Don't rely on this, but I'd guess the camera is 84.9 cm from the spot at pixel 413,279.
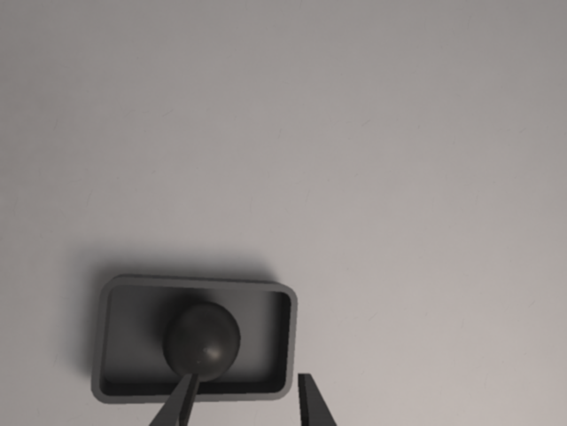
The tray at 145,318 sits 39.3 cm from the camera.
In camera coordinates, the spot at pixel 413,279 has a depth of 47.1 cm.
